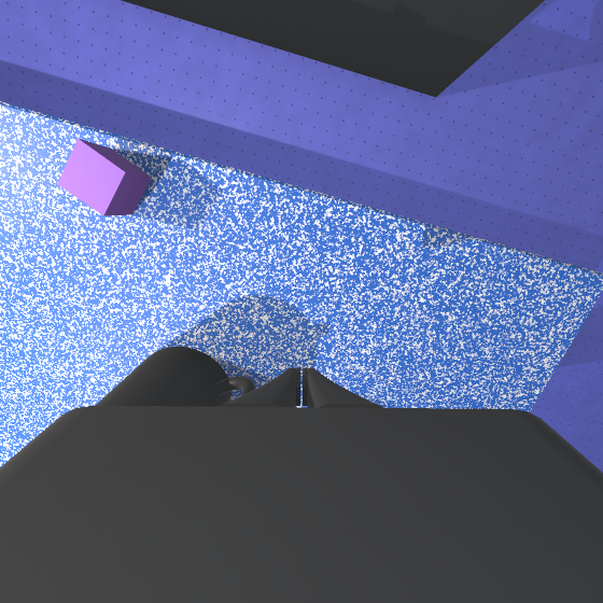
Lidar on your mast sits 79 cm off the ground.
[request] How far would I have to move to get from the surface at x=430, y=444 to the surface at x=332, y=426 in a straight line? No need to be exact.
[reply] 2 cm.
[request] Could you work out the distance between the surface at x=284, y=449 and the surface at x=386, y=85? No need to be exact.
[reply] 94 cm.
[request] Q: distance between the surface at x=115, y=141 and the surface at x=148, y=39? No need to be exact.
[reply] 82 cm.
